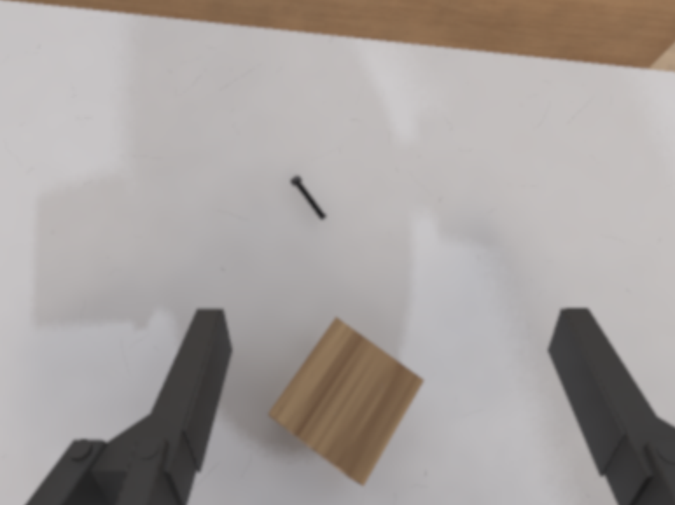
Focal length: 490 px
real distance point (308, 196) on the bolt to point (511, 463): 4.6 inches
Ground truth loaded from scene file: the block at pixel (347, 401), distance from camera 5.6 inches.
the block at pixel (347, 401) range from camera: 5.6 inches
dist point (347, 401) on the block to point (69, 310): 3.9 inches
